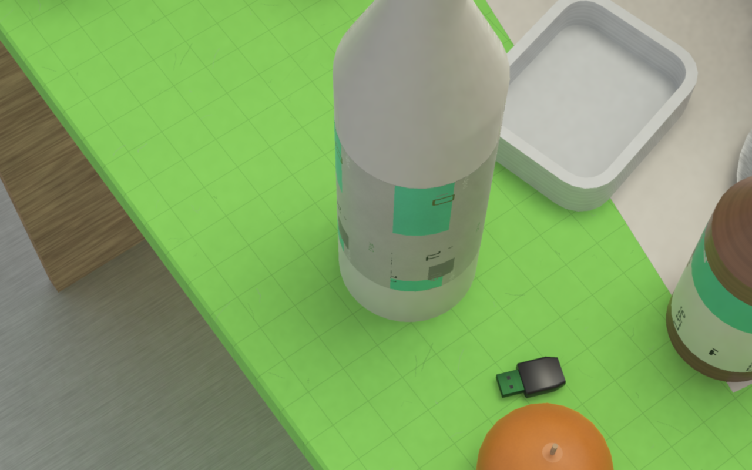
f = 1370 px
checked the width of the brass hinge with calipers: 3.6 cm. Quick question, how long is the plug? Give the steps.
Distance ≈ 71.7 cm
Edges: (498, 386), (562, 371)
Size in the image = √((562 - 498)² + (386 - 371)²) = 66 px
True size = distance · size in the image / focal length = 71.7 · 66 / 1370 = 3.5 cm
